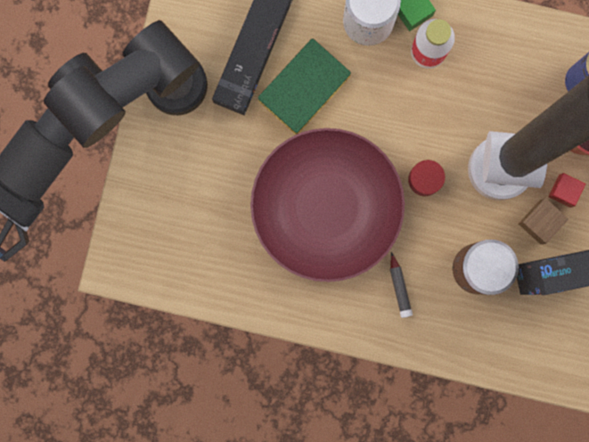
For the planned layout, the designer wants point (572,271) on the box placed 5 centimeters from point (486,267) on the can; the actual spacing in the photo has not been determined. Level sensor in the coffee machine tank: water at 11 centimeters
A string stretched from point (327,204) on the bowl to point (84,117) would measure 40 centimeters.
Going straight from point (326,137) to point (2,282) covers 116 centimeters.
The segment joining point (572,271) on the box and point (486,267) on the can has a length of 11 centimeters.
